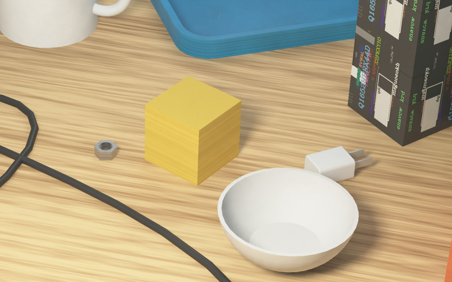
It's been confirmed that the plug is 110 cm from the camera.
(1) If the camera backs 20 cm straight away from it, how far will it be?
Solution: 130 cm.
